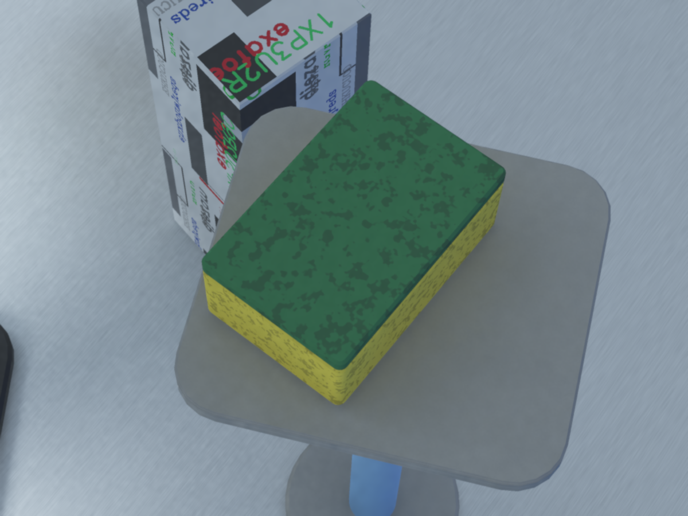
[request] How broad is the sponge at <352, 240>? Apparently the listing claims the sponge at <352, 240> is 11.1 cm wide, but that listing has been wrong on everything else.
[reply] 6.8 cm.
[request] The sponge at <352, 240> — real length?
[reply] 9.8 cm.
